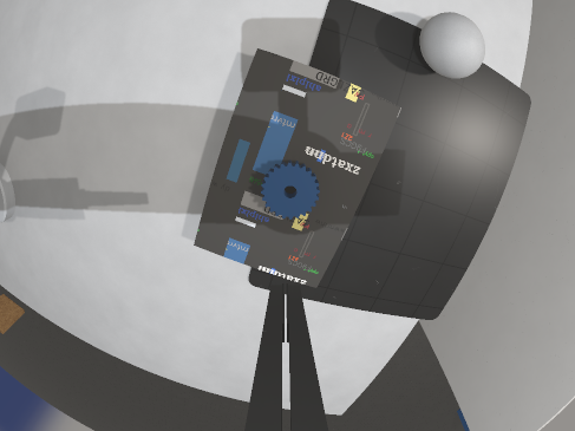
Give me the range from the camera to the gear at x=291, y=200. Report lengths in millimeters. 216 mm.
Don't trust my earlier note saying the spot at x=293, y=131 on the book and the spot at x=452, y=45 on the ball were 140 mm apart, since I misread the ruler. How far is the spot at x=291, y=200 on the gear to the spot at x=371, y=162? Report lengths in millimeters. 72 mm.
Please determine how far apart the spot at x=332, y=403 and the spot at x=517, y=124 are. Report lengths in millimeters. 461 mm.
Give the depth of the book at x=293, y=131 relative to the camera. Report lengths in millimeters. 208 mm.
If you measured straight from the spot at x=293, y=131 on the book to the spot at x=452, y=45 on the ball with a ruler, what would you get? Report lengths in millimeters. 141 mm.
